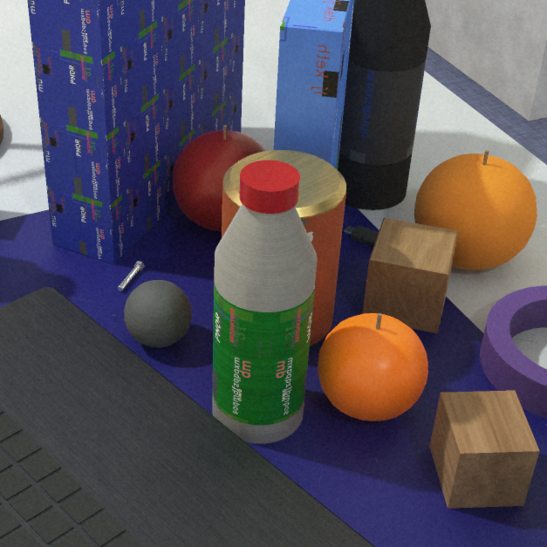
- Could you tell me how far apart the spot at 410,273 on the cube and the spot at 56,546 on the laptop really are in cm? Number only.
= 28
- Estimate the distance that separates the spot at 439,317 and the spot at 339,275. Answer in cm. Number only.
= 8.6
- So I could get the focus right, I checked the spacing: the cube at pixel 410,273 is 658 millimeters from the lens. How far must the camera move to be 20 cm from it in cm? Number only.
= 45.8
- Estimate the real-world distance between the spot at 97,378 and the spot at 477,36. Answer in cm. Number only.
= 198.7
